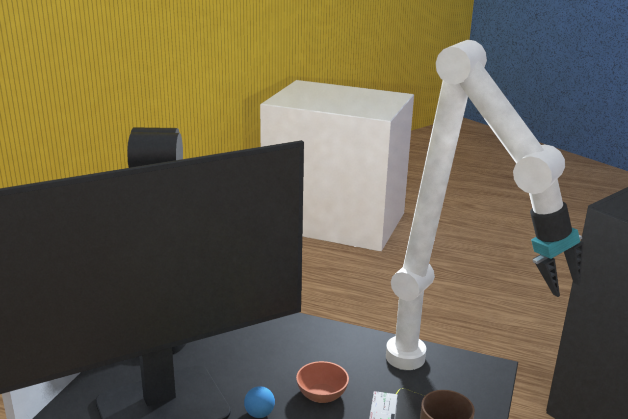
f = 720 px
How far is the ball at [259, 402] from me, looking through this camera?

The depth is 130.5 centimetres.

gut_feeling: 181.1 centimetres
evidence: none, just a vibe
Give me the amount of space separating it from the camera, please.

It's 130.5 centimetres away.

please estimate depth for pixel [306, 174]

I'd say 349.2 centimetres.

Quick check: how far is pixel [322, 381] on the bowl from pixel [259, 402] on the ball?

Somewhere around 16.5 centimetres.

